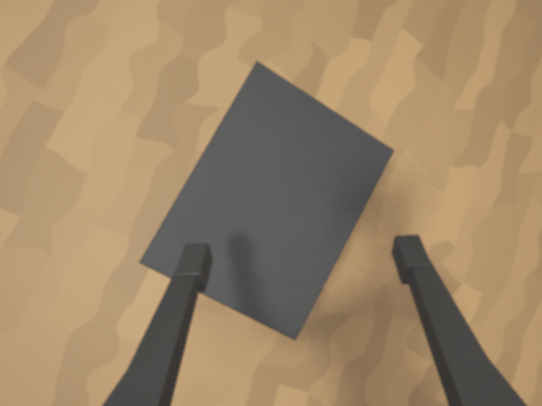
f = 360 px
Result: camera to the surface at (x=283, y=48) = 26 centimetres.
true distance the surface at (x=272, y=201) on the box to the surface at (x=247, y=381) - 13 centimetres.
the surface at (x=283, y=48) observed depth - 26 centimetres.
